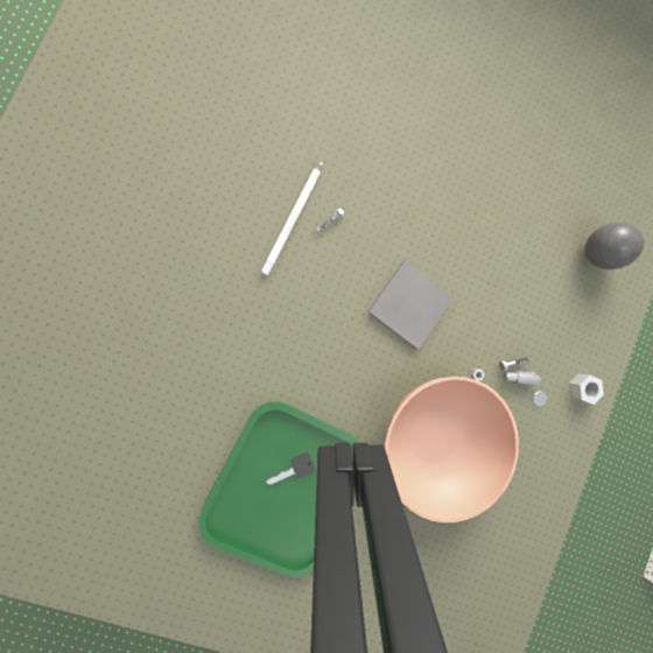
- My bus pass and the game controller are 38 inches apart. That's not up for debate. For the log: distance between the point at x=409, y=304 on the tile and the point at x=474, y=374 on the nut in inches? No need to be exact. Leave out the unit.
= 5
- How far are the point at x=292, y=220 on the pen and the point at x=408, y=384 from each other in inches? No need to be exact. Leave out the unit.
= 9
